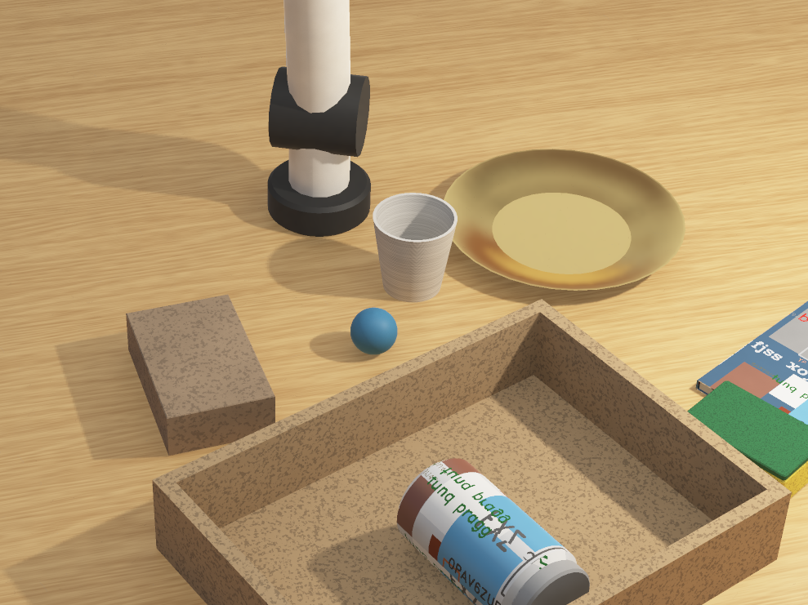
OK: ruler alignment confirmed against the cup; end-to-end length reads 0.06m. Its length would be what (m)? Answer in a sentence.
The span of the cup along its longest direction is 0.06m.
